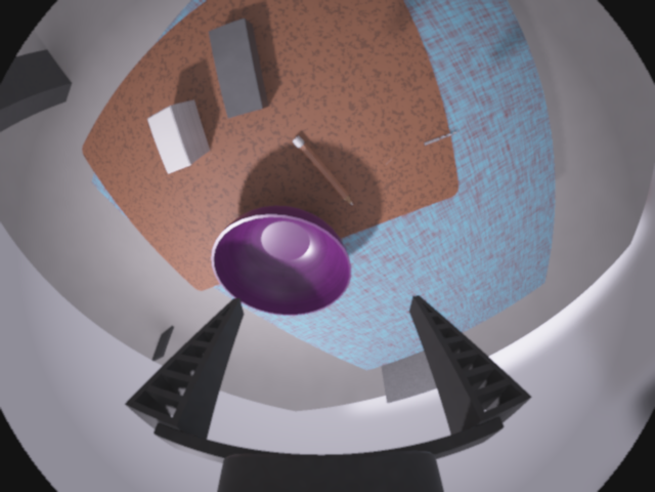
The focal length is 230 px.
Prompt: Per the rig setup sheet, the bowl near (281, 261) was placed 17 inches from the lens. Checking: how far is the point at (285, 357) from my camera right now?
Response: 98.8 inches.

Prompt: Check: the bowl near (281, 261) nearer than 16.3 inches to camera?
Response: No.

